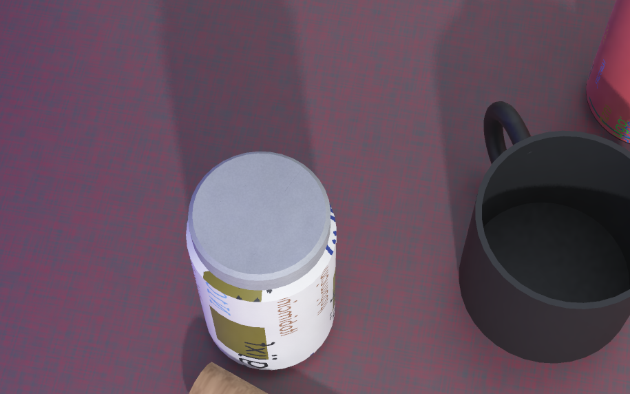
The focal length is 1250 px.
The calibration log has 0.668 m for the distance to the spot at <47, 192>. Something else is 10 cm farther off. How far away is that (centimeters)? 76.8 cm.
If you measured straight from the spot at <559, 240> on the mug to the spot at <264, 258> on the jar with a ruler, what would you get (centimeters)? About 19.7 cm.
